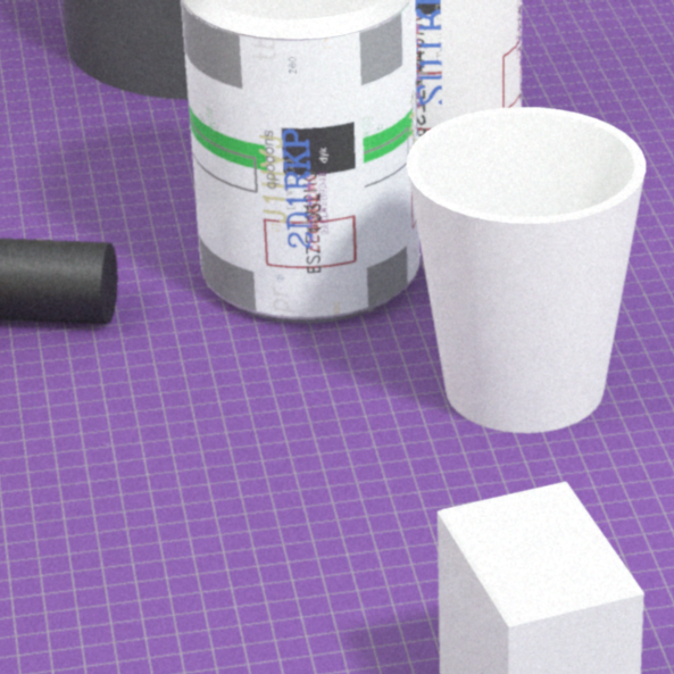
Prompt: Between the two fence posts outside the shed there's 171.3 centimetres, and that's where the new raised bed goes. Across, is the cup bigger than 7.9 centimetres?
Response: no

